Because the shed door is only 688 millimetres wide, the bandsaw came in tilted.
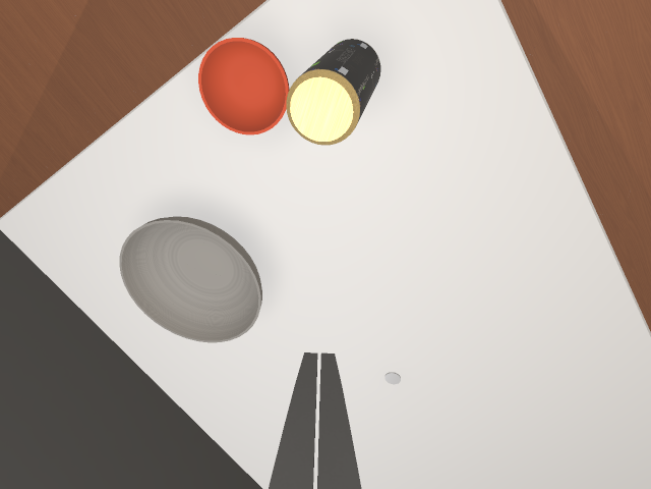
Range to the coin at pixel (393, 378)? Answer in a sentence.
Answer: The coin at pixel (393, 378) sits 636 millimetres from the camera.
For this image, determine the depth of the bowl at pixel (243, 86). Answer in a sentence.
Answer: The scene depth at the bowl at pixel (243, 86) is 466 millimetres.
